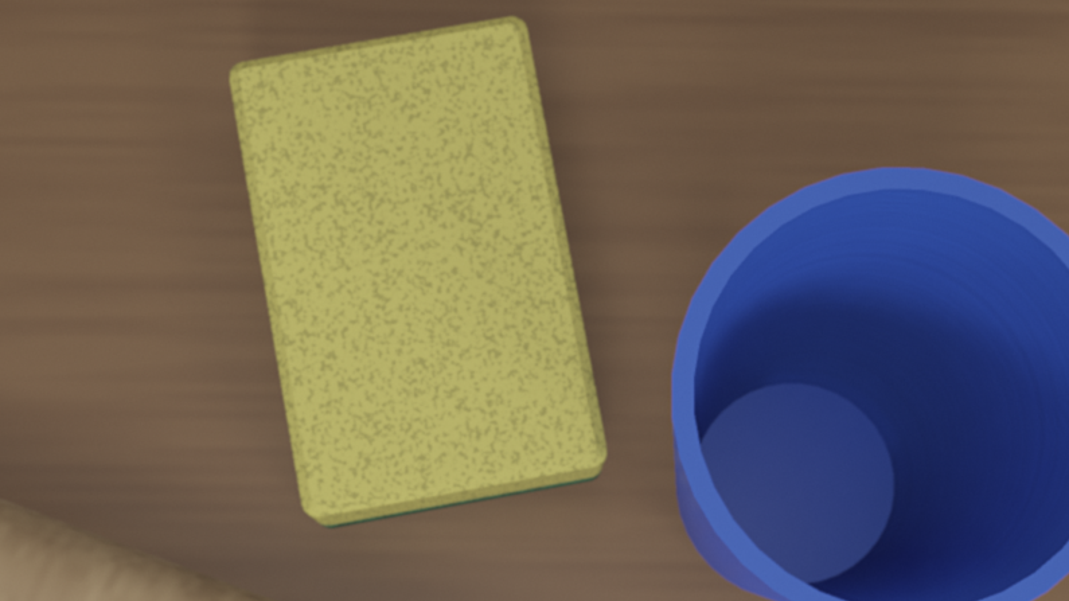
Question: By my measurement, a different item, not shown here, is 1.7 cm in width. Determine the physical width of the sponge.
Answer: Approx. 5.6 cm.

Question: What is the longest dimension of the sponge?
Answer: Approx. 8.8 cm.

